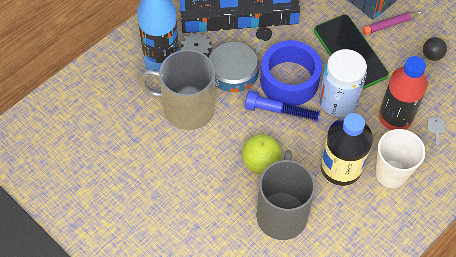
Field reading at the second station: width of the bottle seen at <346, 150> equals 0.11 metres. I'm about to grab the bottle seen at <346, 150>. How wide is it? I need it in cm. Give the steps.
Real span: about 11.0 cm (given)
So the width is 11.0 cm.
